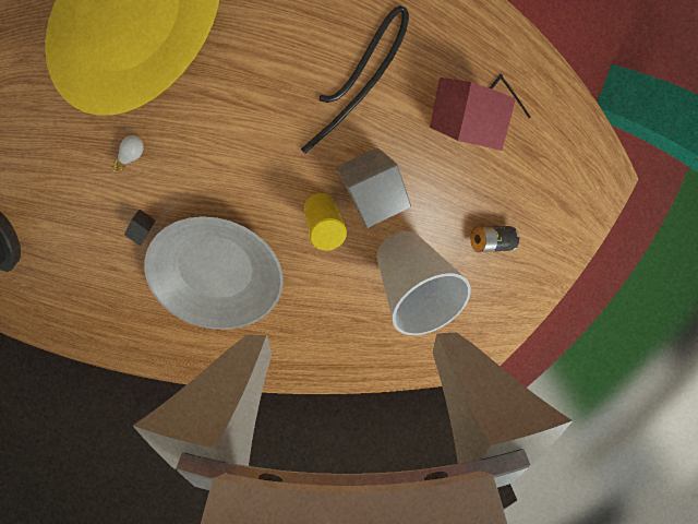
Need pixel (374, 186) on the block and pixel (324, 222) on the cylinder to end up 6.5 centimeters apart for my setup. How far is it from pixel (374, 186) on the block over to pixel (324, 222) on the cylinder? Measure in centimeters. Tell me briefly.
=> 4.9 cm or so.
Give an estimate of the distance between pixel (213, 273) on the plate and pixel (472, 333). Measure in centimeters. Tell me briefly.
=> approx 45.9 cm
